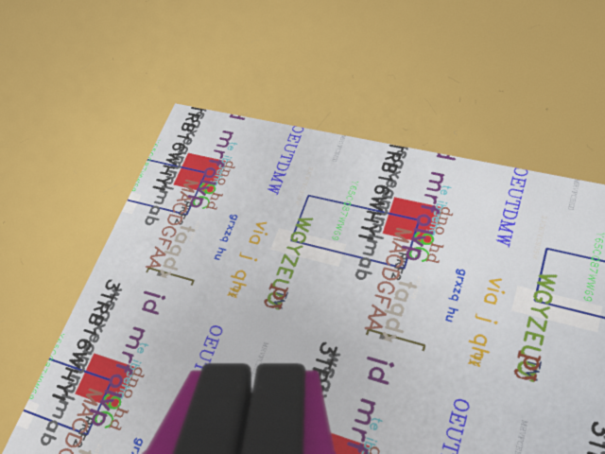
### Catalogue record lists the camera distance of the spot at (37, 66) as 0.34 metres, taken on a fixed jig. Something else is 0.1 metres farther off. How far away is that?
Going by the figure you gave, it's 0.44 metres.

